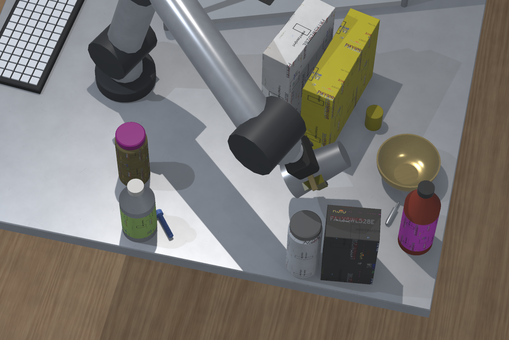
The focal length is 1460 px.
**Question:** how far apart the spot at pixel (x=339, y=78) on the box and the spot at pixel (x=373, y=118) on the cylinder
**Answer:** 0.16 m

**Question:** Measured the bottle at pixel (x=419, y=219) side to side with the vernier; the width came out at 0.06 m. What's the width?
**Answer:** 0.06 m

